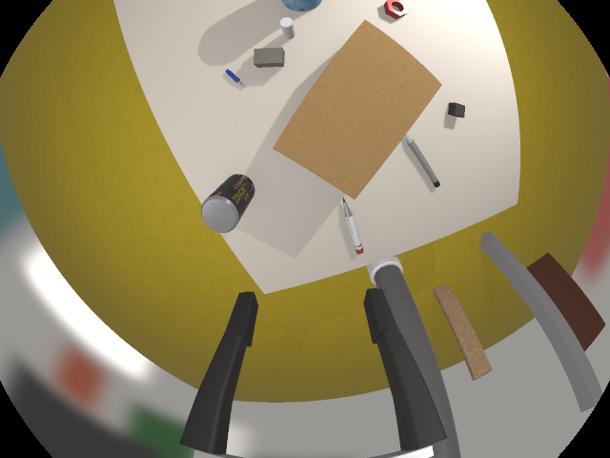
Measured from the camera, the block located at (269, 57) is 26cm away.
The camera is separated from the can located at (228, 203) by 30.2cm.
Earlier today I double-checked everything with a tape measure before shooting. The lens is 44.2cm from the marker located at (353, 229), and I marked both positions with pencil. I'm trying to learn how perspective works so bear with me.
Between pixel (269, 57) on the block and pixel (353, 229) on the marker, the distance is 36.7cm.
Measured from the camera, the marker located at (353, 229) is 44.2cm away.
